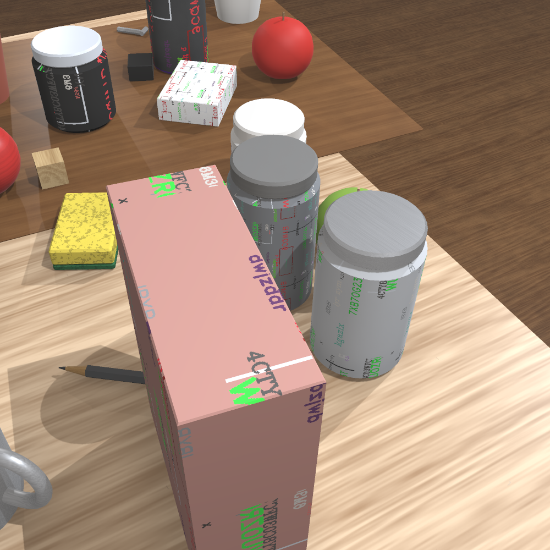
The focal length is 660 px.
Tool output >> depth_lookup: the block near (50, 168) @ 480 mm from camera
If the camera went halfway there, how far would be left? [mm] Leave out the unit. 240
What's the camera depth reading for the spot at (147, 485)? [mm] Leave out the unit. 323
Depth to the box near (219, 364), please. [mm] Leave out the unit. 190
